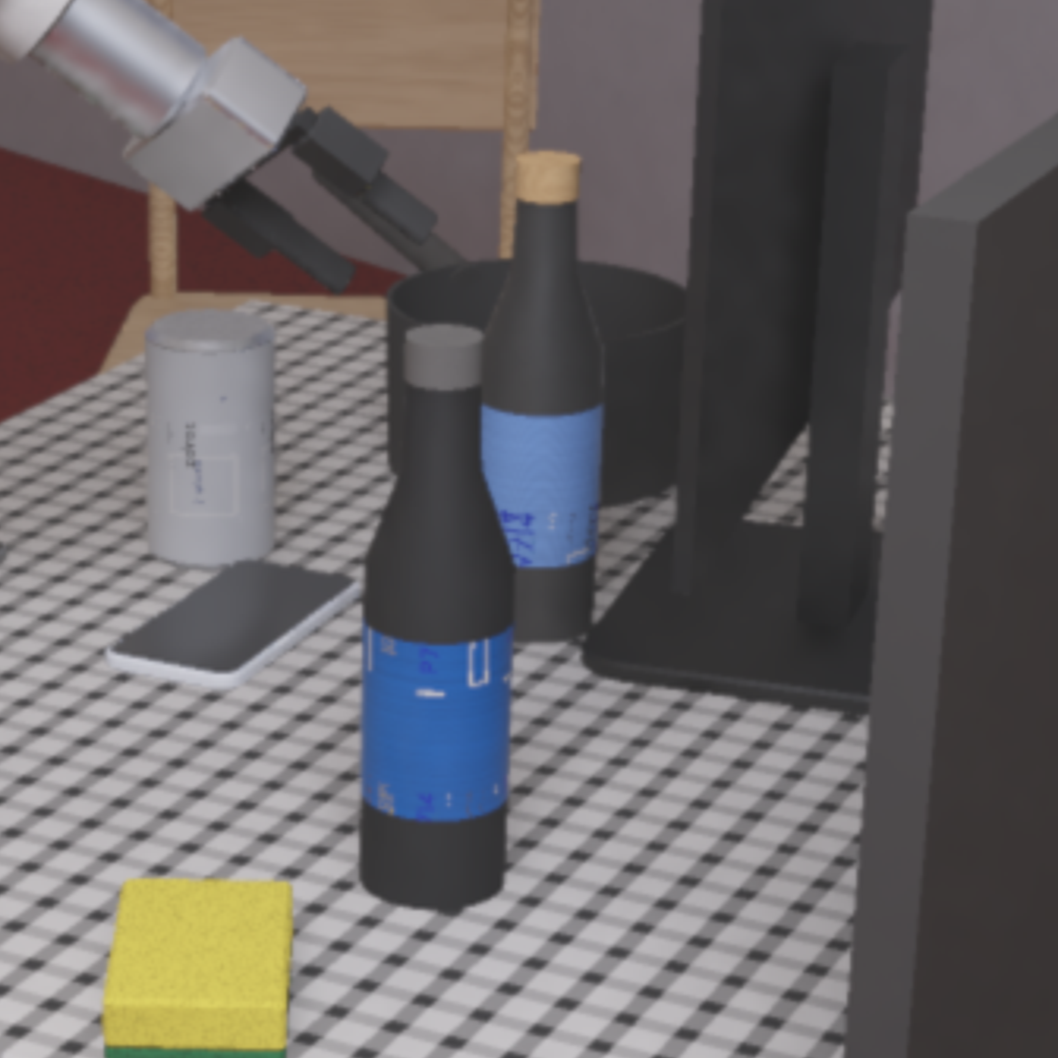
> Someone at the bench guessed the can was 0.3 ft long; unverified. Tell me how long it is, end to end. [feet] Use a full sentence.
The true length of the can, not its pixel size, is 0.4 ft.
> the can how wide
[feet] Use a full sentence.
The can measures 0.2 ft across.
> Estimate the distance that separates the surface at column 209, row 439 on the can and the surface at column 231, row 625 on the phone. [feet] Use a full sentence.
The surface at column 209, row 439 on the can and the surface at column 231, row 625 on the phone are 0.4 ft apart.
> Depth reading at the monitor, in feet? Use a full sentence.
Along the camera's viewing axis, the monitor is 4.8 ft out.
